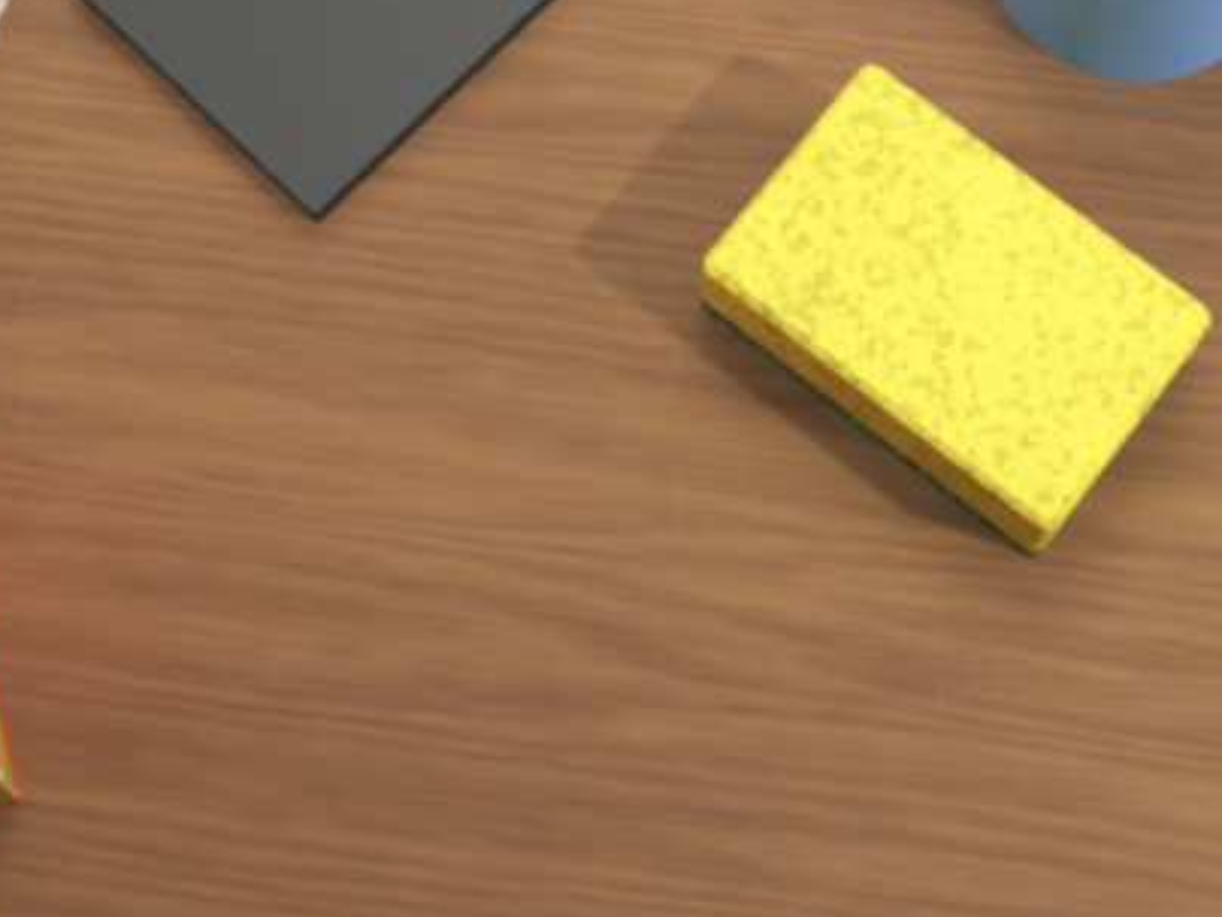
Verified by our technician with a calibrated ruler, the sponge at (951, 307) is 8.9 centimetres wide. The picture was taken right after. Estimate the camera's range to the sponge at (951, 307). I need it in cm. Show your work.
True size ≈ 8.9 cm (from the question)
Endpoints: (858, 425), (1039, 186)
Size in the image = sqrt((1039 - 858)^2 + (425 - 186)^2) = 300 px
Focal length ≈ 3070 px
Depth = focal length * true size / size in the image = 3070 * 8.9 / 300 = 91.1 cm
